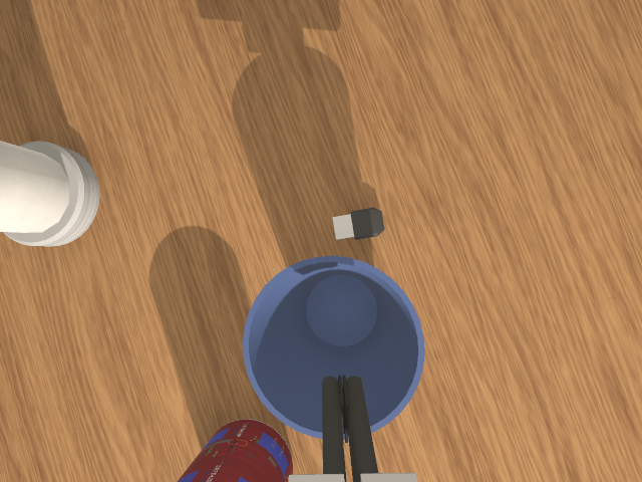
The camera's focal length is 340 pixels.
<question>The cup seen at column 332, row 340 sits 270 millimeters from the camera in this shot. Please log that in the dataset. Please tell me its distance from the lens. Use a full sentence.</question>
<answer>The cup seen at column 332, row 340 has a depth from the camera of 270 millimeters.</answer>
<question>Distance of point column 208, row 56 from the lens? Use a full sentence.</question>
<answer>The range from the camera to point column 208, row 56 is 293 millimeters.</answer>
